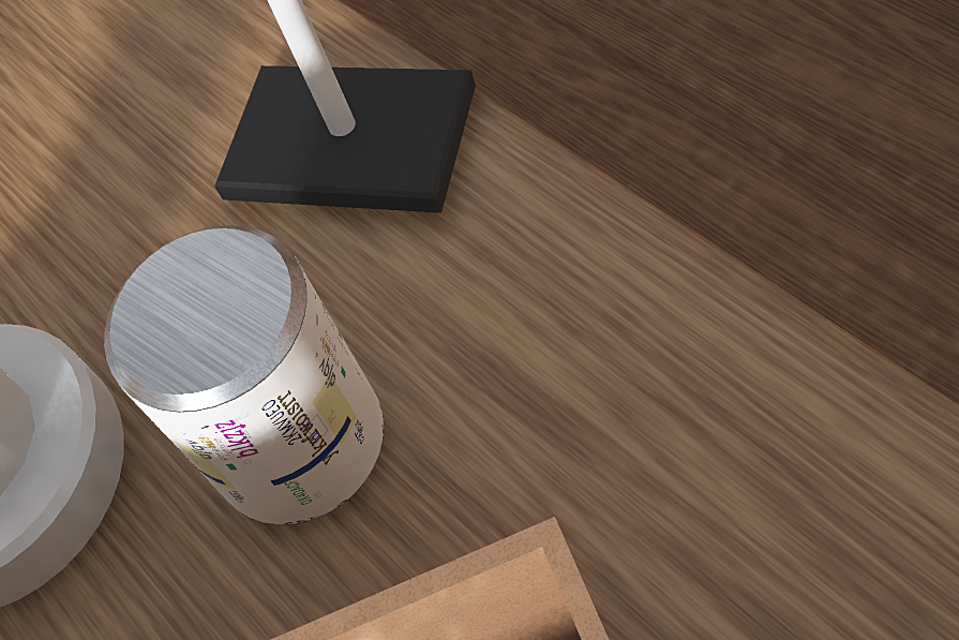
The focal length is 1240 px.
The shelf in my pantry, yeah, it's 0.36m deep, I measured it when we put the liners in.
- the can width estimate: 0.071m
